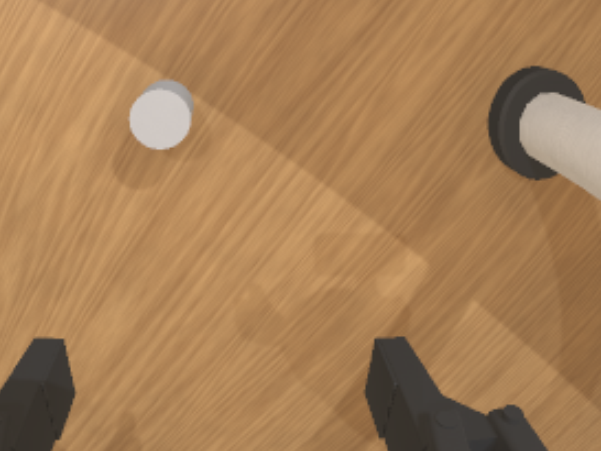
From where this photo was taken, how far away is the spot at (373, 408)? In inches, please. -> 4.6 in
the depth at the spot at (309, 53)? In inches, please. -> 13.4 in
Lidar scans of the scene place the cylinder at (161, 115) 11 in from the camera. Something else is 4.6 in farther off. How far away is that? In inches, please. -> 15.6 in
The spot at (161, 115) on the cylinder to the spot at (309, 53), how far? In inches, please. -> 4.2 in
